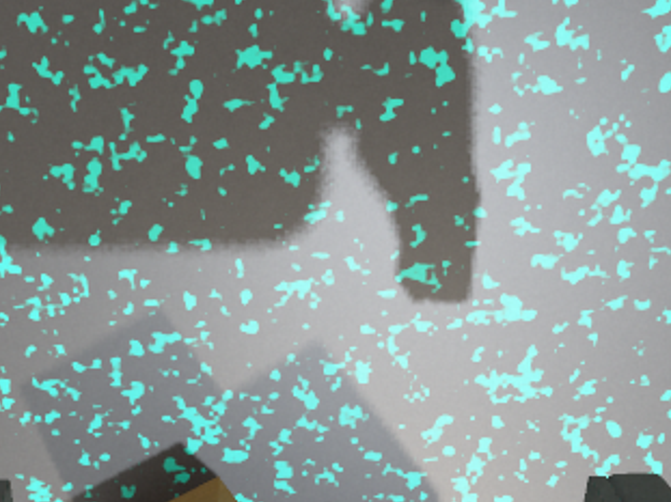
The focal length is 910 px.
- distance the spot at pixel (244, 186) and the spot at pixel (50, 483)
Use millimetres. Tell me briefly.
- Close to 80 mm.
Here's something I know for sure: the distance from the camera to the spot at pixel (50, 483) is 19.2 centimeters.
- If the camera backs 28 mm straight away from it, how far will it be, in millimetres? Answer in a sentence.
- It works out to 220 mm.
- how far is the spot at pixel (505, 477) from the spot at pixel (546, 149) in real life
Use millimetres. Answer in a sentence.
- I get 74 mm.
